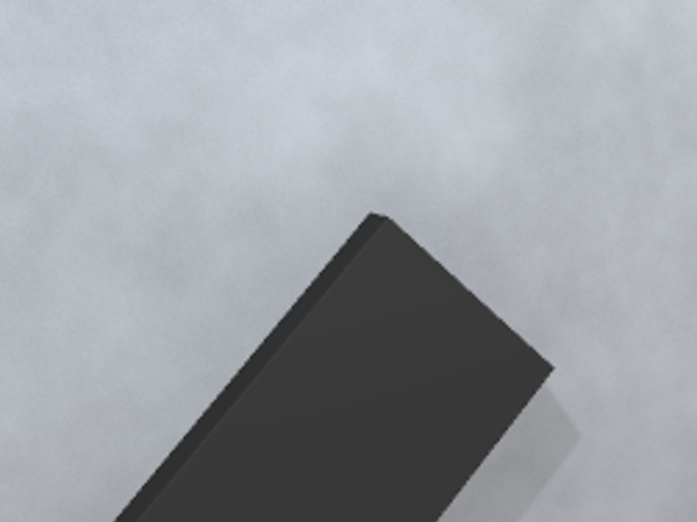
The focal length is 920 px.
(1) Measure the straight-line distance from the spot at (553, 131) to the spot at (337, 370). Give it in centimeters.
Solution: Just about 11.3 cm.
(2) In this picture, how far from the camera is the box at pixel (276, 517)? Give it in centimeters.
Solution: 28.2 cm, roughly.
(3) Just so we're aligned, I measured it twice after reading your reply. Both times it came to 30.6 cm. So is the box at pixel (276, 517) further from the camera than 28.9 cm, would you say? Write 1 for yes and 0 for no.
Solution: 1
